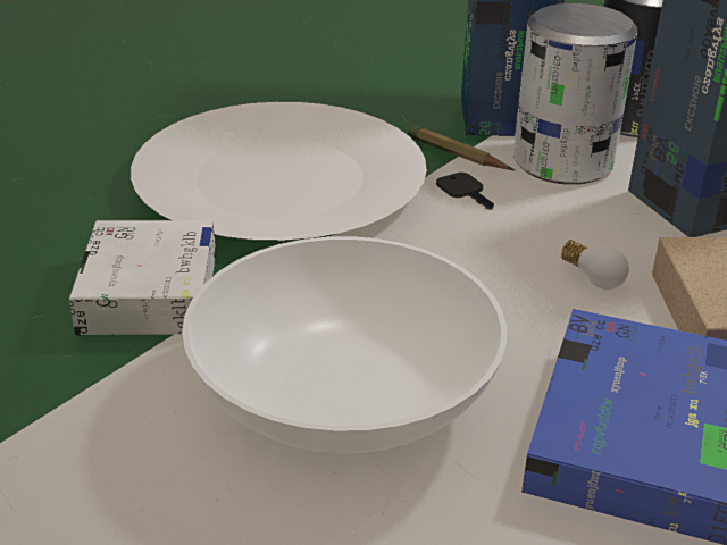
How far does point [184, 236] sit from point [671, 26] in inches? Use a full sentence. Between point [671, 26] and point [184, 236], the distance is 13.1 inches.
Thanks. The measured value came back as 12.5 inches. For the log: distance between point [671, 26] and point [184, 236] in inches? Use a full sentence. Measured in 3D, the distance from point [671, 26] to point [184, 236] is 12.5 inches.
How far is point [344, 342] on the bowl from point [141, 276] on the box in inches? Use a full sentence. The 3D distance between point [344, 342] on the bowl and point [141, 276] on the box comes to 4.6 inches.
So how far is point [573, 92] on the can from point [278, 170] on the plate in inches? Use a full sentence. The 3D distance between point [573, 92] on the can and point [278, 170] on the plate comes to 8 inches.
